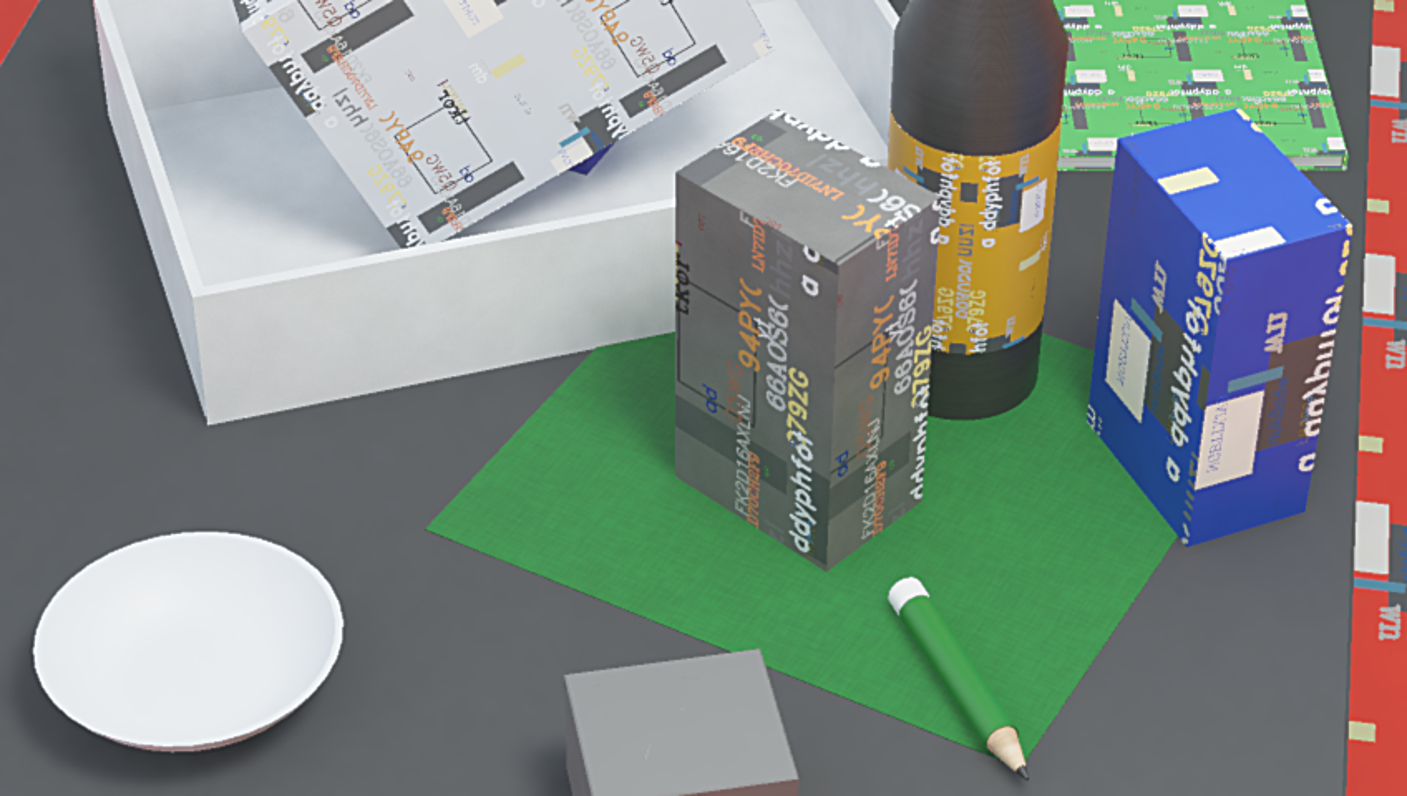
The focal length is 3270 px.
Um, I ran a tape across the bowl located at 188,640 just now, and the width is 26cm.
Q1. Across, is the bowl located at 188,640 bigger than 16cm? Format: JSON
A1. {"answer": true}

